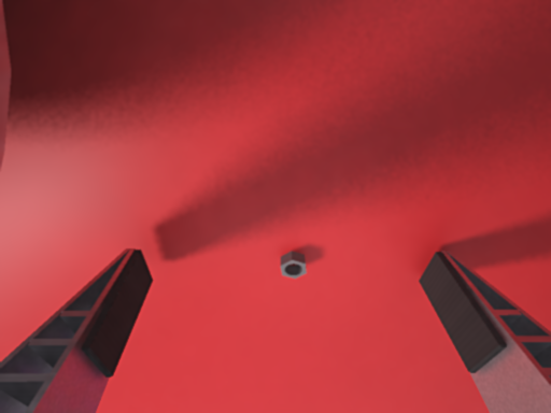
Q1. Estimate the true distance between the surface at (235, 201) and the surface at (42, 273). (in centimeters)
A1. Estimated: 9.6 cm.

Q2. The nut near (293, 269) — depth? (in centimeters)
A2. 10.6 cm from the camera.

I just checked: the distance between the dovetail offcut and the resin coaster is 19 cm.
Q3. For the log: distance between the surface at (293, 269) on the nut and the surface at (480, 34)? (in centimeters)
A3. Somewhere around 8.9 cm.

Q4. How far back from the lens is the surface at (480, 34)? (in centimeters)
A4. About 6 cm from the camera.

